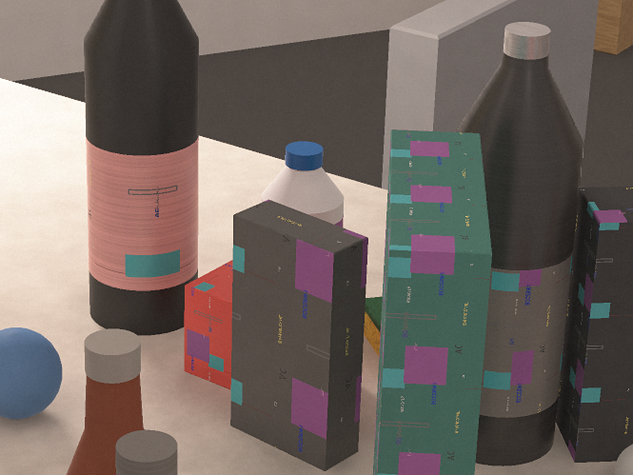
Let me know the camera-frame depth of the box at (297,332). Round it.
131 centimeters.
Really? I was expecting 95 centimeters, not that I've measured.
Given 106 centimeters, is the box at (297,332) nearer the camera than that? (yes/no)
No.
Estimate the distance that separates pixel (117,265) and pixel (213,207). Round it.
26 centimeters.
